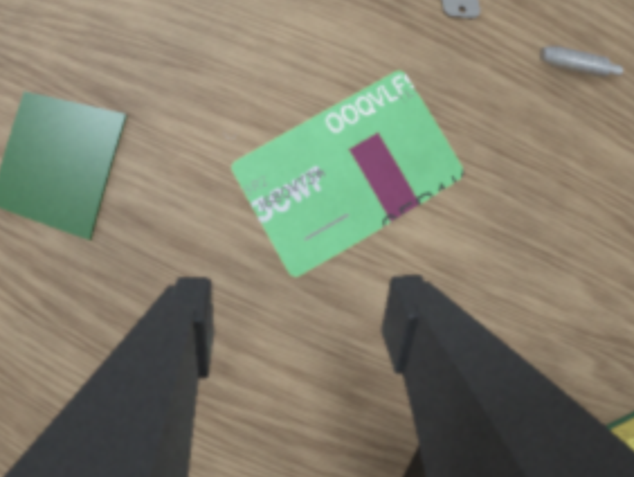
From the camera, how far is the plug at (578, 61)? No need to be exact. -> That's 7 in.
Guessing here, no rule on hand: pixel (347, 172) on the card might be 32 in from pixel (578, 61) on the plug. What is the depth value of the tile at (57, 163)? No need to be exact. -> Roughly 7 in from the viewpoint.
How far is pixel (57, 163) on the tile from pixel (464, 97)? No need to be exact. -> approx 7 in
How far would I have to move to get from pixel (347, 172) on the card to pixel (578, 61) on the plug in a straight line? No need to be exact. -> Looks like 5 in.
